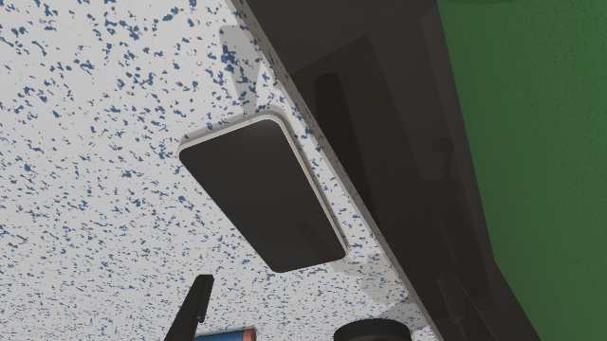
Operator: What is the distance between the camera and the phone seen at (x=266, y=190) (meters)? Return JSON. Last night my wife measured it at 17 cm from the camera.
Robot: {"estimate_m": 0.17}
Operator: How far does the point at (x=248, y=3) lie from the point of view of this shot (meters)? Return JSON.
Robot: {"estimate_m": 0.68}
